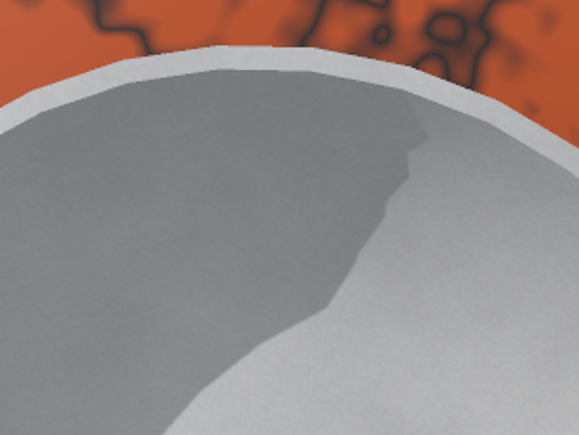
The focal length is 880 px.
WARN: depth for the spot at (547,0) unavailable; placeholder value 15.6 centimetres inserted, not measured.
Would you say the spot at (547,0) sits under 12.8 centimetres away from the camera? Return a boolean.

False

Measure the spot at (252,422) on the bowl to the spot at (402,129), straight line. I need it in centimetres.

5.4 centimetres.

